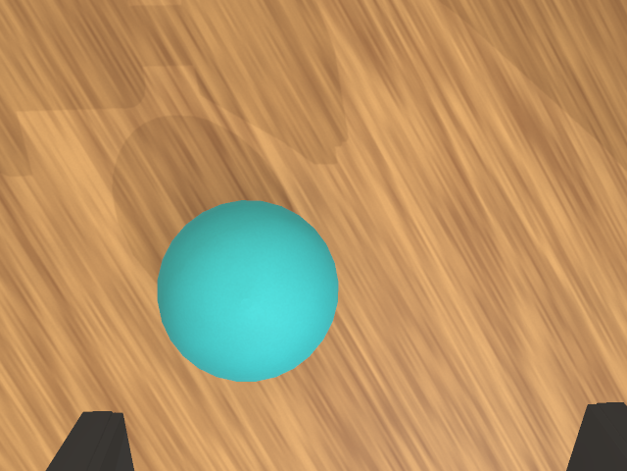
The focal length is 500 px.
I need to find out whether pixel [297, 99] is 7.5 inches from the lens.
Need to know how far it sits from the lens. approximately 8.7 inches
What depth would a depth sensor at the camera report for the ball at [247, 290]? approximately 6.1 inches
